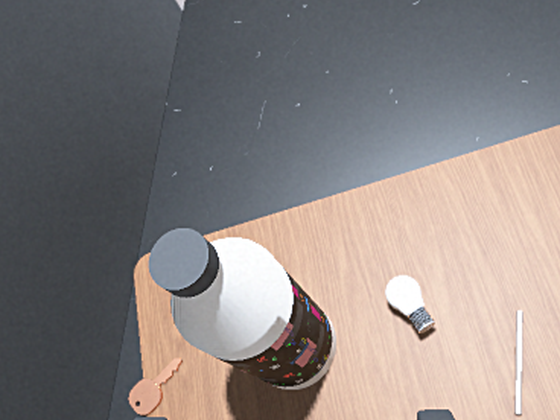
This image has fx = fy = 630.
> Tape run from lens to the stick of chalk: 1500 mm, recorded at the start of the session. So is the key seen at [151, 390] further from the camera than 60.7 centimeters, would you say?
No.
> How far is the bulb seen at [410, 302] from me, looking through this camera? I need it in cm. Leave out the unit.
42.4
